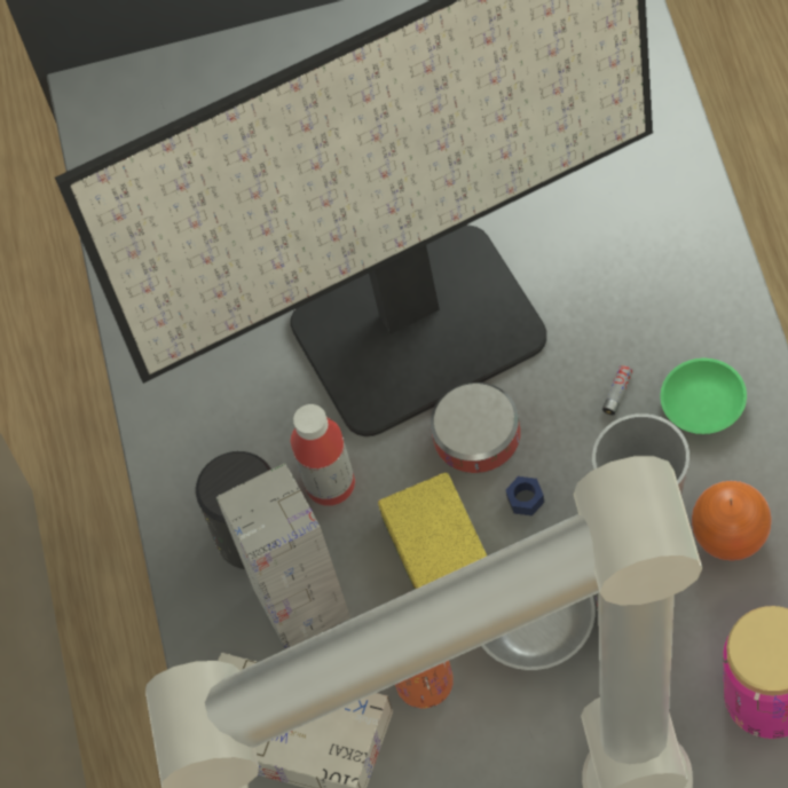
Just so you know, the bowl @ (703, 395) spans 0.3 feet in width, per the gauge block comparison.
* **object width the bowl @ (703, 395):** 0.3 feet.
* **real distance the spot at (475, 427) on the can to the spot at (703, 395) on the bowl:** 0.8 feet.
